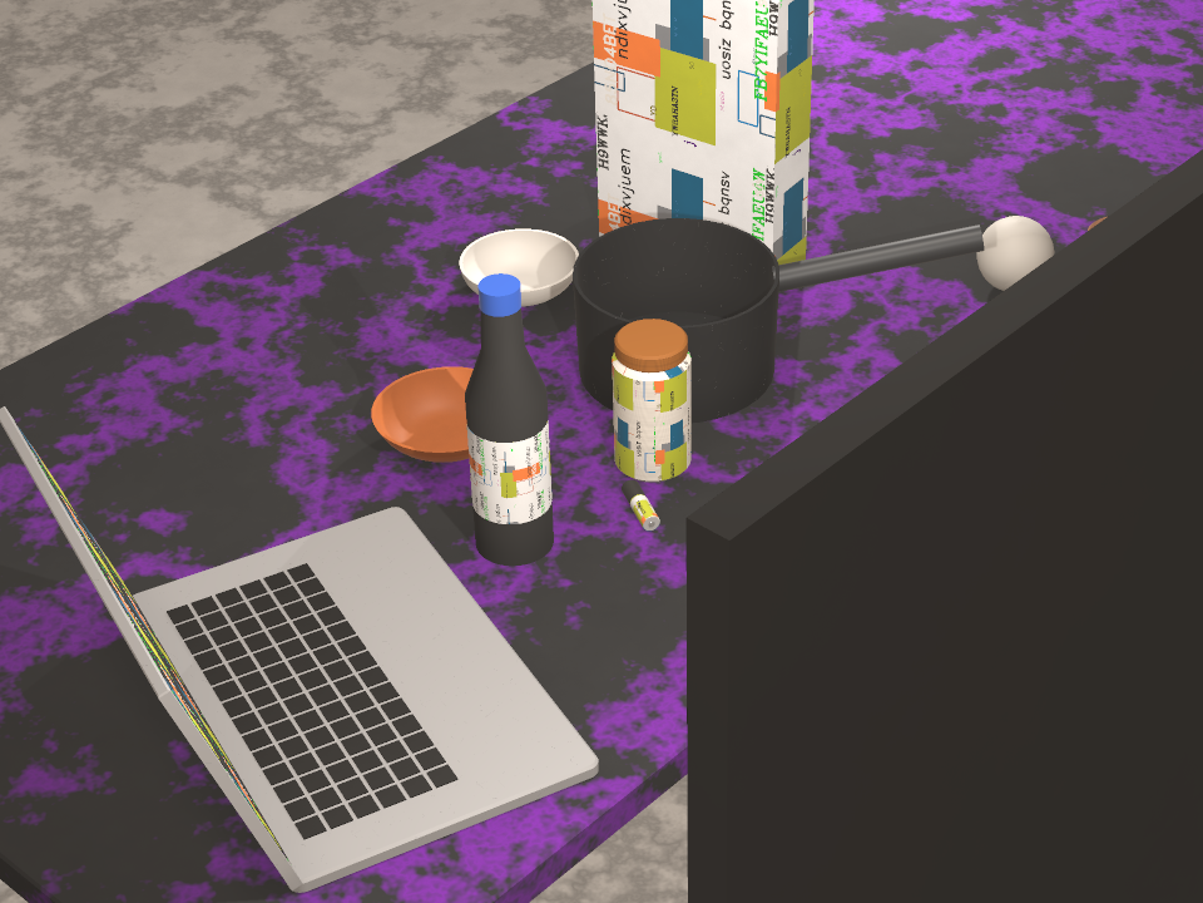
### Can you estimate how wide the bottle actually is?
6 cm

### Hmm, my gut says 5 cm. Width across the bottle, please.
6 cm

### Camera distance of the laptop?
161 cm

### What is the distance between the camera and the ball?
198 cm

